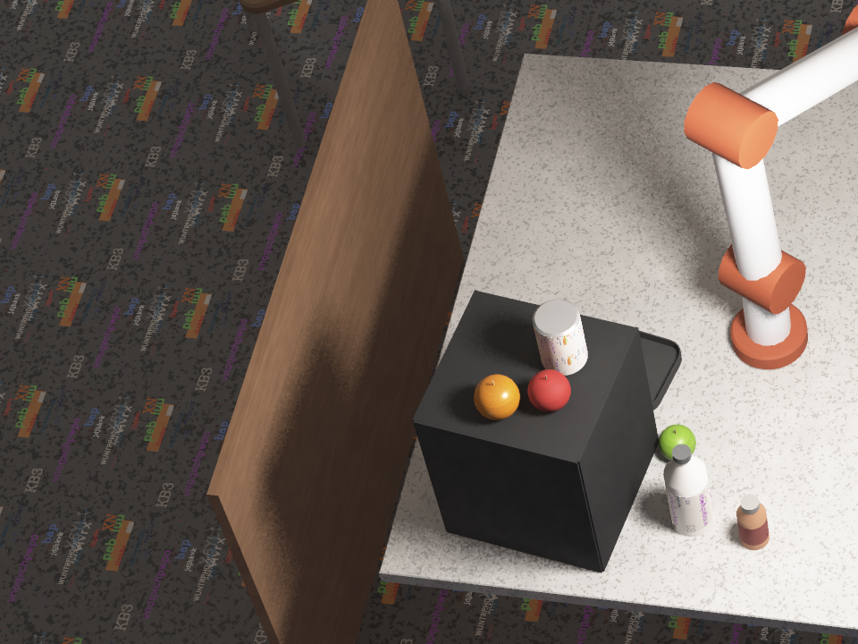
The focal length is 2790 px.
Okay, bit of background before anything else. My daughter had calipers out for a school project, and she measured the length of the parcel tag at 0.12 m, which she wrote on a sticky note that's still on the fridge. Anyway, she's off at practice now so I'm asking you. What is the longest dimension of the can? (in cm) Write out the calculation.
Distance ≈ 434.4 cm
Edges: (551, 300), (568, 374)
Span in pixels = √((568 − 551)² + (374 − 300)²) = 76 px
Physical span = distance × span in pixels / focal length = 434.4 × 76 / 2790 = 11.8 cm
